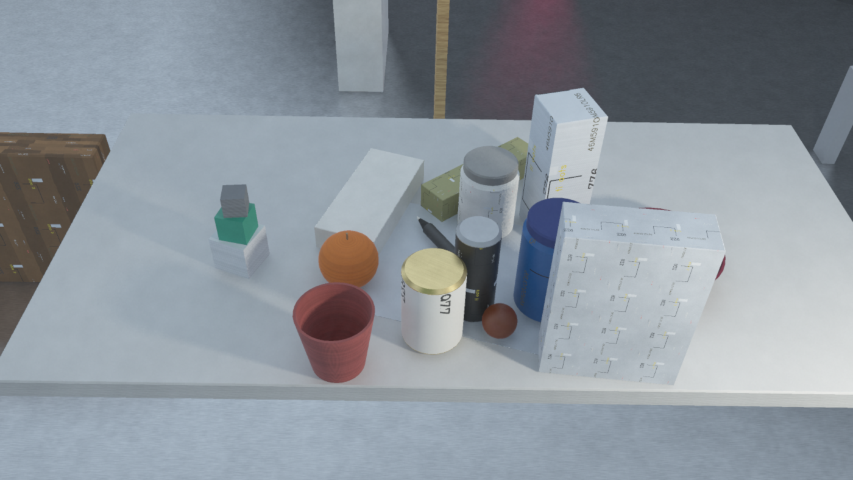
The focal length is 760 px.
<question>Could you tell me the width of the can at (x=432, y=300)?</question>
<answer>The can at (x=432, y=300): about 7.1cm.</answer>
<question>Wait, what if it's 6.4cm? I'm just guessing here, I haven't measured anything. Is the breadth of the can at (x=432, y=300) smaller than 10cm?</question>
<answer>yes</answer>
